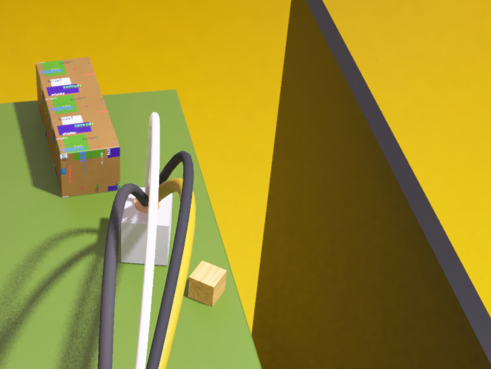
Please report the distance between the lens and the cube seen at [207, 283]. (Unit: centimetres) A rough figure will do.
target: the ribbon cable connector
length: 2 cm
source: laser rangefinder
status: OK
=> About 115 cm.
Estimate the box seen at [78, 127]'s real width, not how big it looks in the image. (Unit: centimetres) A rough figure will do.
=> About 8 cm.
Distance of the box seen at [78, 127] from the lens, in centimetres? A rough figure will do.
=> About 129 cm.
